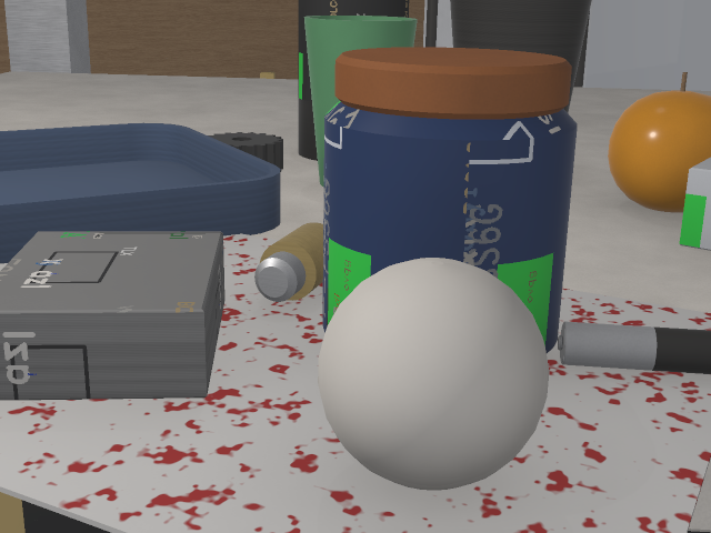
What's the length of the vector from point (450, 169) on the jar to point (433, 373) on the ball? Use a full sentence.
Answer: A string stretched from point (450, 169) on the jar to point (433, 373) on the ball would measure 82 millimeters.
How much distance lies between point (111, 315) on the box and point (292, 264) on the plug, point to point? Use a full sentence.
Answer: The distance from point (111, 315) on the box to point (292, 264) on the plug is 93 millimeters.
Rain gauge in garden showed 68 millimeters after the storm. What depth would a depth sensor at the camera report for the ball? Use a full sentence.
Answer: The z-distance from the camera to the ball is 201 millimeters.
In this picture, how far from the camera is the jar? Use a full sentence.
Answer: Measured from the camera, the jar is 264 millimeters away.
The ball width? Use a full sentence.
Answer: Measured across, the ball comes to 54 millimeters.
